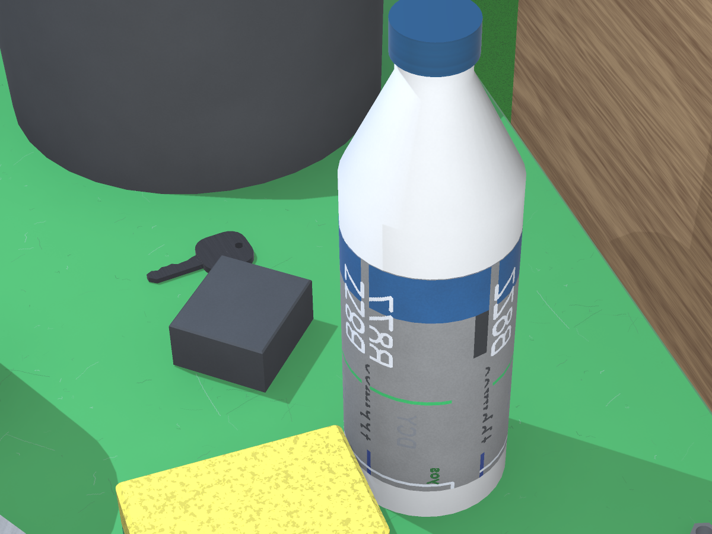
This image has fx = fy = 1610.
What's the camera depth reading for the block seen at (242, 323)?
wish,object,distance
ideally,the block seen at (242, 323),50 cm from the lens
Depth: 67.1 cm.
